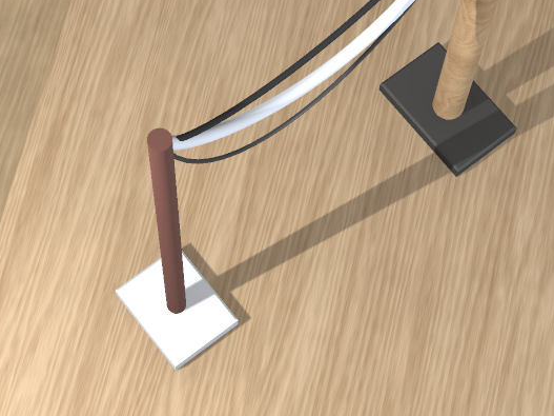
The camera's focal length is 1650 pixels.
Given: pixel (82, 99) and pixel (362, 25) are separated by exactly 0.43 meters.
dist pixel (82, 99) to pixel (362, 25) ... 0.43 meters
